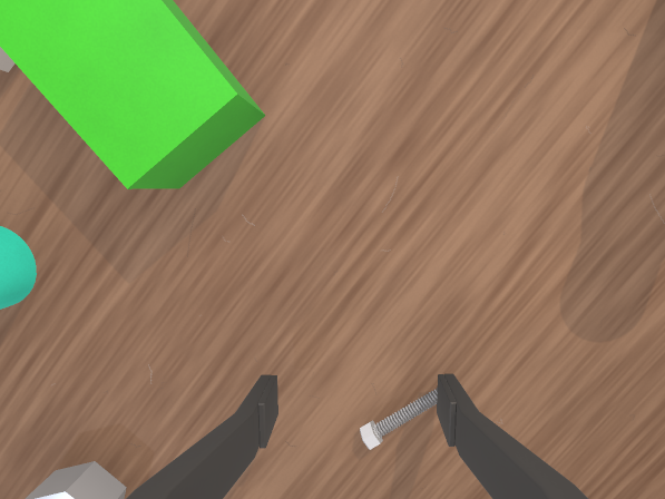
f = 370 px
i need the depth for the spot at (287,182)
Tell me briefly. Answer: Around 15 centimetres.
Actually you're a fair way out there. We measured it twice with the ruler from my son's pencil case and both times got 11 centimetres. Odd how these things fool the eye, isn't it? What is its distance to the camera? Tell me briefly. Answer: 11 centimetres, going by the figure you gave.
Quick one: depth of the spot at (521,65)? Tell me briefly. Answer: 9.9 centimetres.
